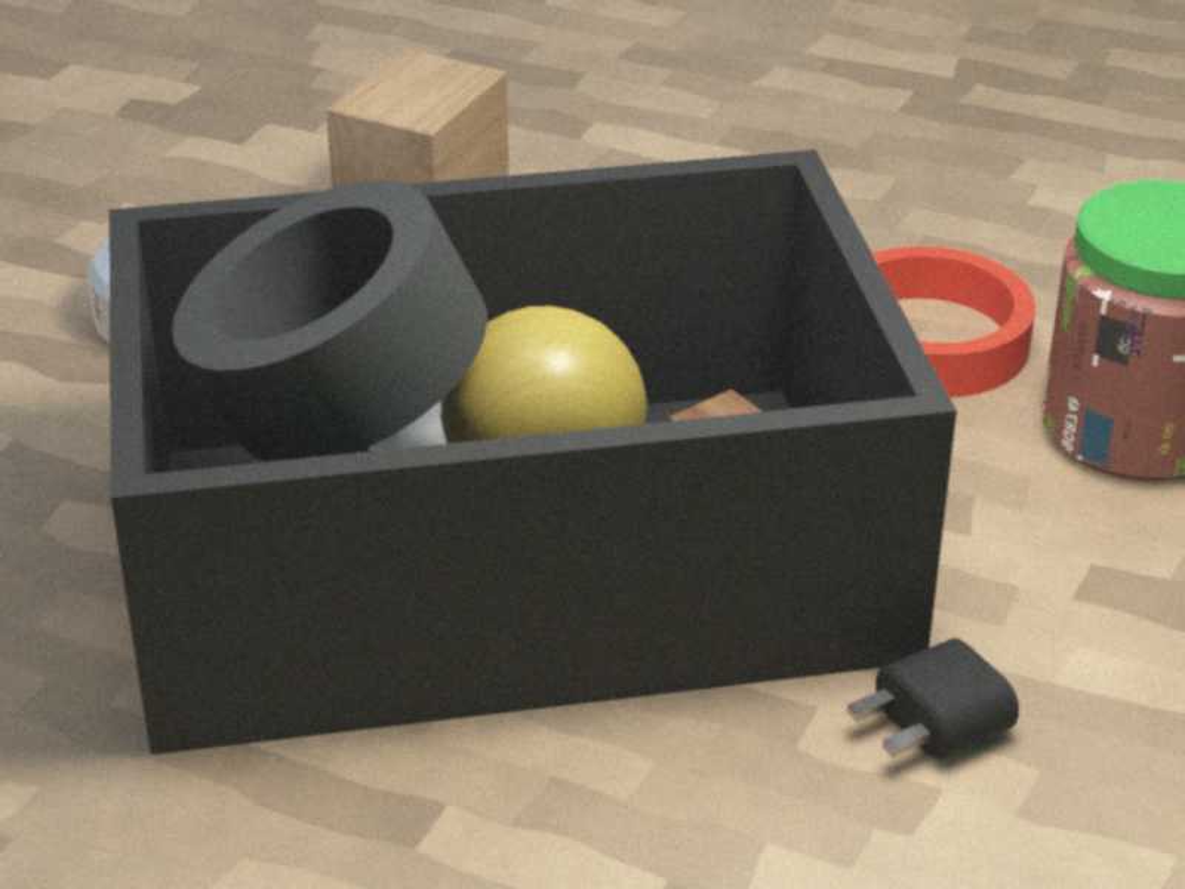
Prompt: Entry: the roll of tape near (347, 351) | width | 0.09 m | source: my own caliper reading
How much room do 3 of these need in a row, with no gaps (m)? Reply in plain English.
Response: That would be 0.27 m.

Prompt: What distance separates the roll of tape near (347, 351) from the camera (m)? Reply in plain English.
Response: It's 0.68 m away.

